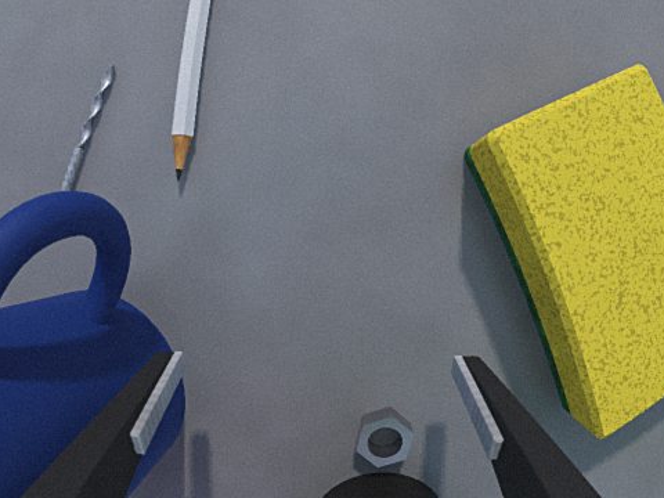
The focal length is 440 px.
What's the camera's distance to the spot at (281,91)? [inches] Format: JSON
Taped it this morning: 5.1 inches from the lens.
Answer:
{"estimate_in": 5.1}
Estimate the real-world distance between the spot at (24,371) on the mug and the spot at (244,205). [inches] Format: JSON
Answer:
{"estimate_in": 3.1}
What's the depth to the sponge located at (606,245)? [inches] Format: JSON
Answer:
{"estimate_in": 4}
